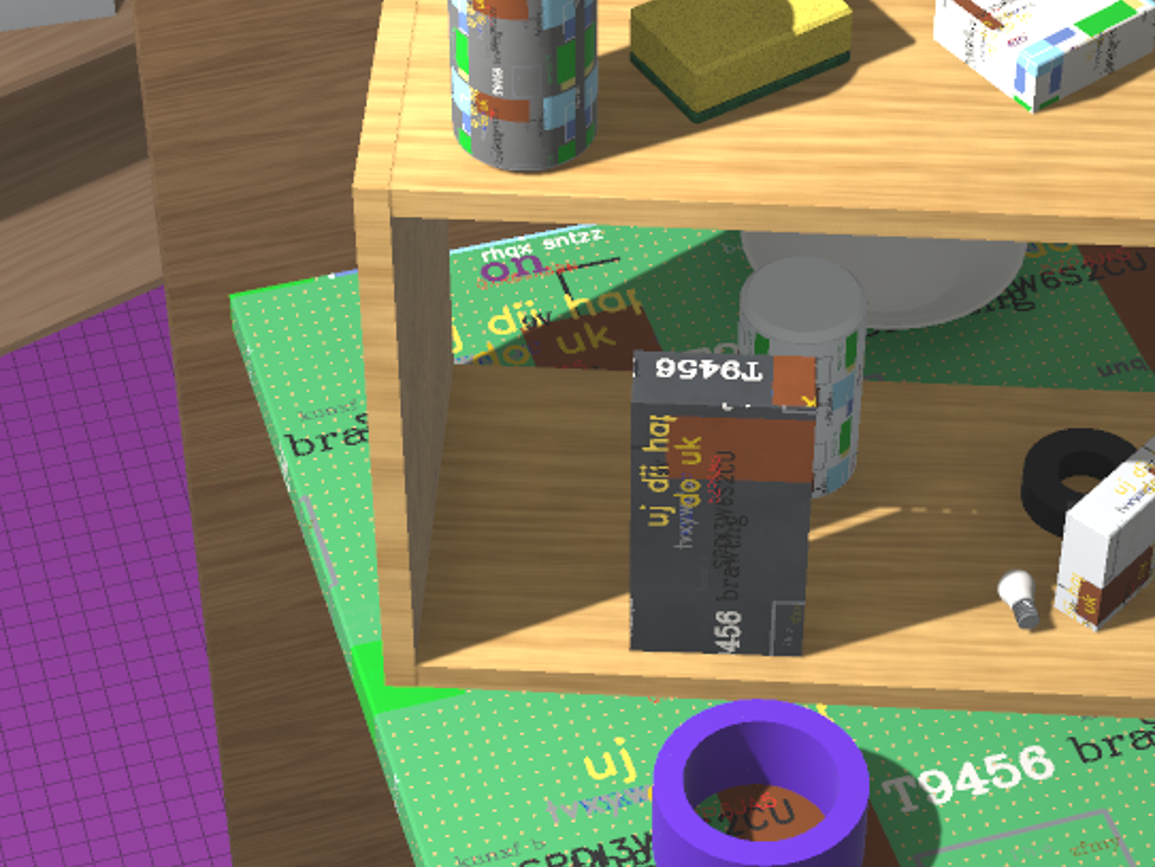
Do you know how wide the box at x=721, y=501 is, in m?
approx. 0.09m
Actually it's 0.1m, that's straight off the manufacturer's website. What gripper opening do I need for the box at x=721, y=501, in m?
0.1m
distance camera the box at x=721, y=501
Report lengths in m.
approx. 2m
